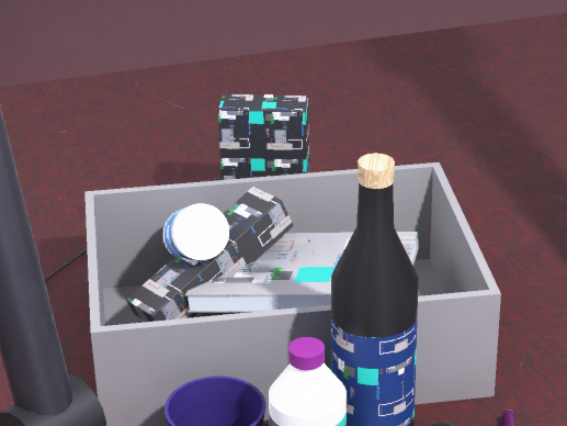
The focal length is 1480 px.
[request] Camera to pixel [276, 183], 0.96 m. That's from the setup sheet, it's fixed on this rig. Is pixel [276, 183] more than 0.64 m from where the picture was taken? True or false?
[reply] true
